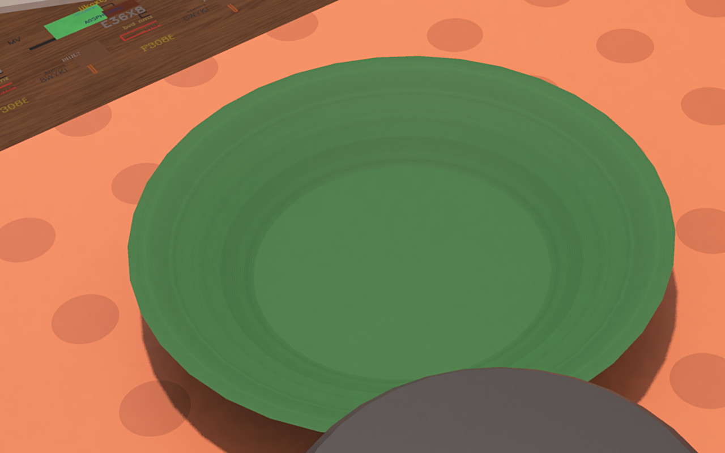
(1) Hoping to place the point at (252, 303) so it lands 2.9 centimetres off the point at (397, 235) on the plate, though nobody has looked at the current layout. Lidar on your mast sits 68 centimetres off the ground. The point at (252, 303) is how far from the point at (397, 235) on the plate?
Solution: Roughly 4.8 centimetres
